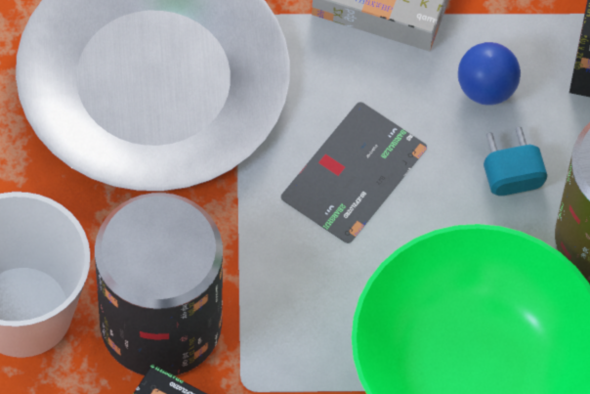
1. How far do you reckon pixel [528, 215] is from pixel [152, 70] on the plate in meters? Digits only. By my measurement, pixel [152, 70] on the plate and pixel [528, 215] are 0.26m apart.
0.26
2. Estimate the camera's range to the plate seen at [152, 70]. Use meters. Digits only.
2.05
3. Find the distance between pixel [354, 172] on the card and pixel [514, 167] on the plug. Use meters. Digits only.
0.1
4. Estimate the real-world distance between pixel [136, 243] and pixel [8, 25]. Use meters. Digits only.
0.25
